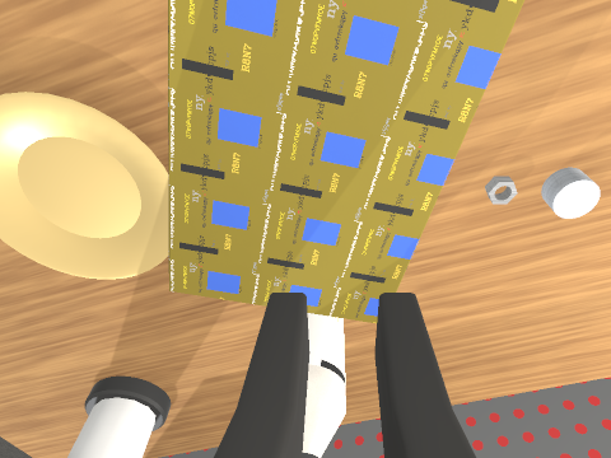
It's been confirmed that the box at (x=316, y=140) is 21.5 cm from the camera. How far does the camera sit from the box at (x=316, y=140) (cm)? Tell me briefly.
It's 21.5 centimetres away.
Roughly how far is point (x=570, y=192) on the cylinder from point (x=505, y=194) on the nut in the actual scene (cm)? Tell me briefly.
It comes to 4.7 centimetres.
